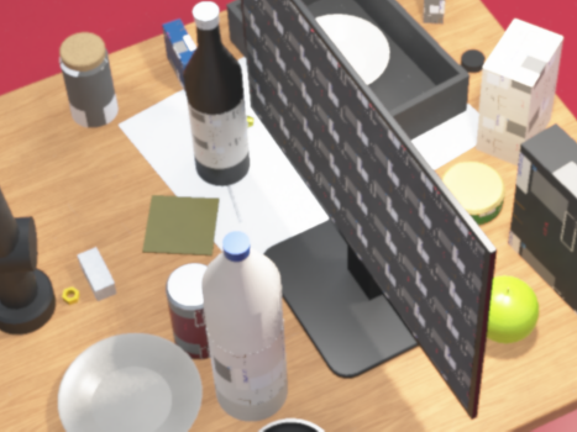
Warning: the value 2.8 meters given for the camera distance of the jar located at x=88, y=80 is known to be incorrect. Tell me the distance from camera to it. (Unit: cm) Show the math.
Real span ≈ 6.3 cm
Edge pixels: (65, 84), (111, 75)
Span in the image = √((111 - 65)² + (84 - 75)²) = 47 px
Focal length ≈ 1560 px
Distance from the camera = focal length × real span / span in the image = 1560 × 6.3 / 47 = 209.1 cm
